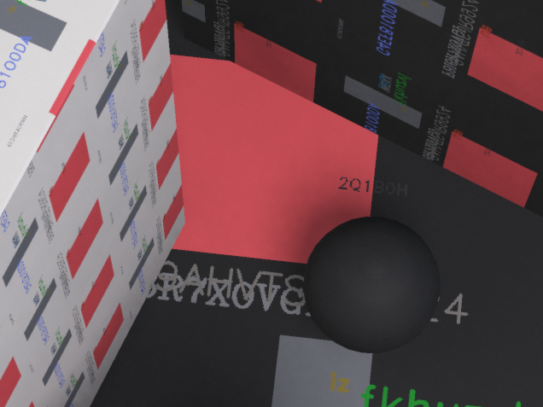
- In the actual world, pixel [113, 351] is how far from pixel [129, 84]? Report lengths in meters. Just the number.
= 0.204
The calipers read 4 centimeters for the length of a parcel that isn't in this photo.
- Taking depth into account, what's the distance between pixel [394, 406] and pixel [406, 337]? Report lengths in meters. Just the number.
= 0.04
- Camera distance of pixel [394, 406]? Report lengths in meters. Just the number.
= 0.835
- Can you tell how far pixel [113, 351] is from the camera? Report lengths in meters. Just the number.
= 0.829
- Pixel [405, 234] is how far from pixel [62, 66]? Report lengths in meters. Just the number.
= 0.258
